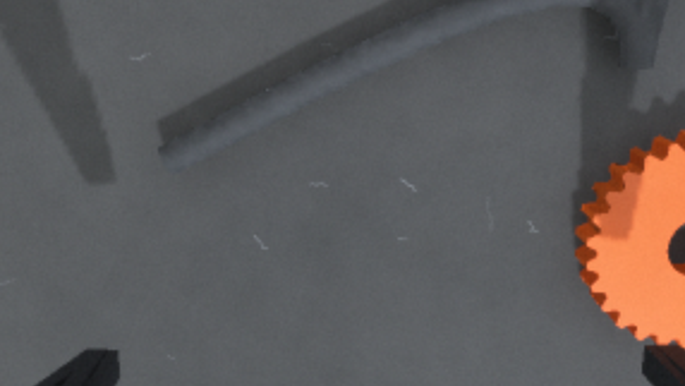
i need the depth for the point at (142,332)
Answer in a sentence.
Measured from the camera, the point at (142,332) is 6.9 inches away.
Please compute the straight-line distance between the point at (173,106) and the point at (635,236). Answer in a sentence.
In the real scene, the point at (173,106) and the point at (635,236) are separated by 4 inches, point to point.
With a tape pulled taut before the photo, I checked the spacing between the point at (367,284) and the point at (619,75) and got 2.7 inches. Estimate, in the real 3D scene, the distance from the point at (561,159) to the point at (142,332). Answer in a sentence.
Between the point at (561,159) and the point at (142,332), the distance is 4 inches.
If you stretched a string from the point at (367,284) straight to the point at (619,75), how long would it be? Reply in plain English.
Straight-line distance, the point at (367,284) to the point at (619,75): 2.7 inches.
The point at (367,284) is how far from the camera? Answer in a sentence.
The range from the camera to the point at (367,284) is 6.8 inches.
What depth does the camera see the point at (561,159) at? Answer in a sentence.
The distance between the lens and the point at (561,159) is 6.5 inches.
